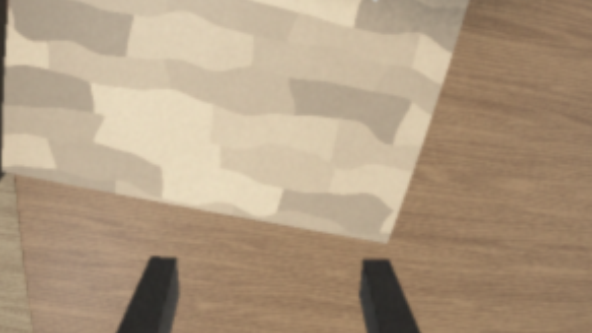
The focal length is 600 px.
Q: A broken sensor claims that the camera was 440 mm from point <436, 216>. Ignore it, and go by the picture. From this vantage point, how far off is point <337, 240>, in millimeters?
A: approximately 463 mm
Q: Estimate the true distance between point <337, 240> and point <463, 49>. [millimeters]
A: approximately 173 mm
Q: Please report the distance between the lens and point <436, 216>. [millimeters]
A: approximately 457 mm
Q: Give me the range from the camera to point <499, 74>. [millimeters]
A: approximately 408 mm
